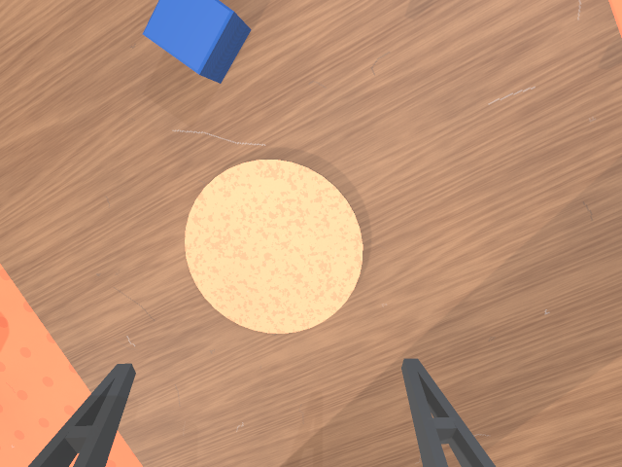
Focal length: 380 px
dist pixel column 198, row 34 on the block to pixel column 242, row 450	24 centimeters
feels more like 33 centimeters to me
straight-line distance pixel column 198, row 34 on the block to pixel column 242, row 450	24 centimeters
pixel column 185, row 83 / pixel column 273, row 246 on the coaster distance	9 centimeters
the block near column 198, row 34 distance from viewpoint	16 centimeters
